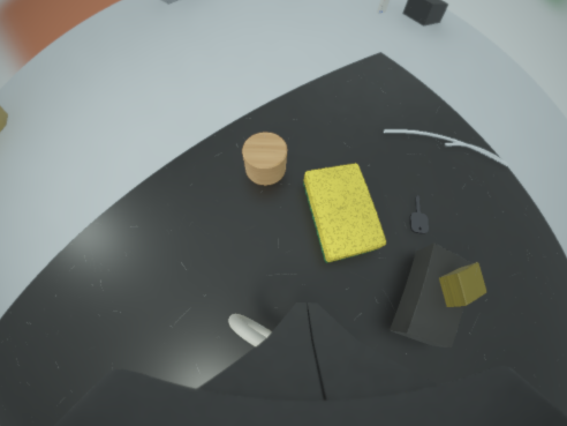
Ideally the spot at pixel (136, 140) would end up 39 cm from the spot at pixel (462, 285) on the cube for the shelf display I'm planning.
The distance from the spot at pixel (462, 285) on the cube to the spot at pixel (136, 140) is 152 cm.
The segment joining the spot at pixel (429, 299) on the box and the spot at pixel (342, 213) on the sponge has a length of 12 cm.
